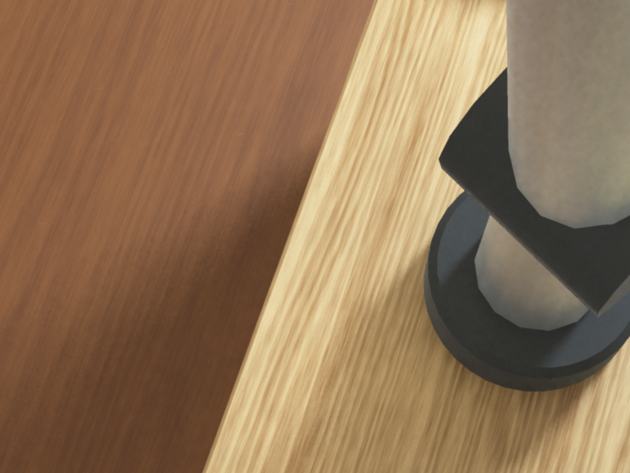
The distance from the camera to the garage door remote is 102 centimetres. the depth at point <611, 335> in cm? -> About 74.9 centimetres from the camera.
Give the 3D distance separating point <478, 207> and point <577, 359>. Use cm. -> ~8.5 centimetres
